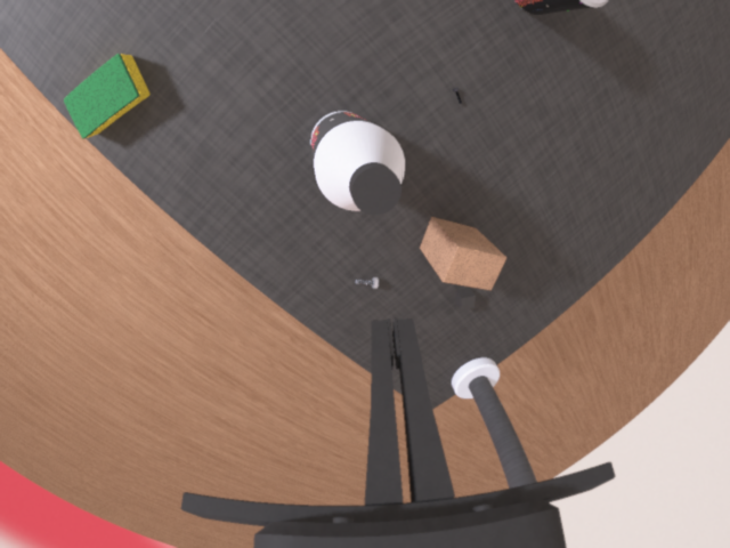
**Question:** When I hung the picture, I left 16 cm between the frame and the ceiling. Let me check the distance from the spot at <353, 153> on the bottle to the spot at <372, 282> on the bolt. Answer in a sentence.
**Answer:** Measured in 3D, the distance from the spot at <353, 153> on the bottle to the spot at <372, 282> on the bolt is 25.5 cm.

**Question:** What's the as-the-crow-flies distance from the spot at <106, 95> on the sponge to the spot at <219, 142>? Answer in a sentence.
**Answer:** Between the spot at <106, 95> on the sponge and the spot at <219, 142>, the distance is 14.2 cm.

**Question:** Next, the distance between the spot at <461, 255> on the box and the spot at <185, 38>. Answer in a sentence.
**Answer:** The 3D distance between the spot at <461, 255> on the box and the spot at <185, 38> comes to 38.1 cm.

